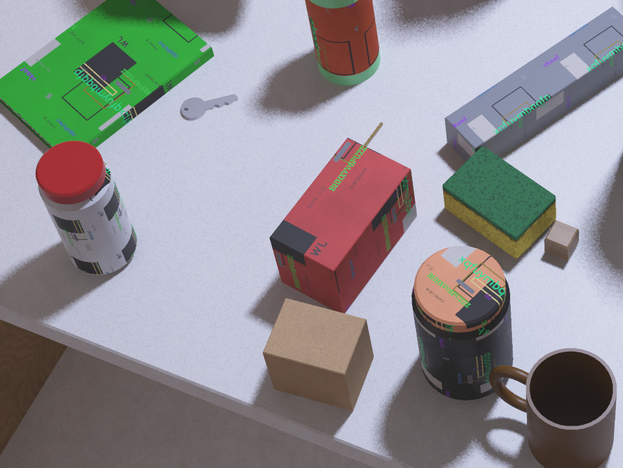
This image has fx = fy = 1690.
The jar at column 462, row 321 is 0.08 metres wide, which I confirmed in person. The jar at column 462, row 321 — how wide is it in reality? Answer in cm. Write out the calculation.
Physical size = 8.0 cm (from the question)
So the width is 8.0 cm.
